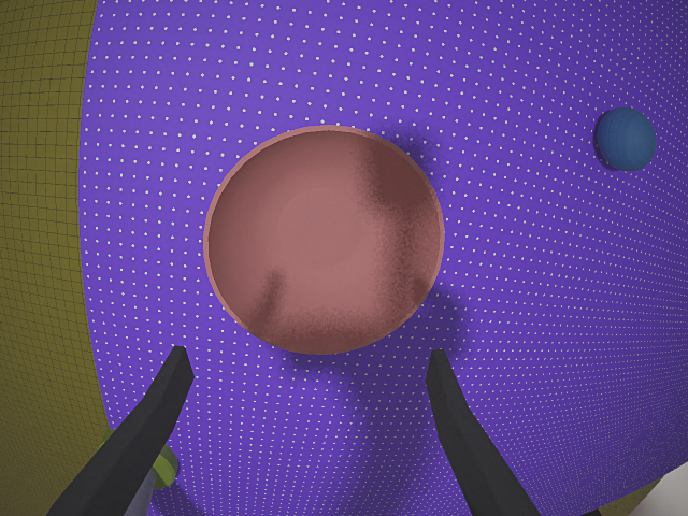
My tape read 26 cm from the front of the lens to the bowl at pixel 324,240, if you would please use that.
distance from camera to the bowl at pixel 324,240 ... 26 cm
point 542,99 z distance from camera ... 25 cm
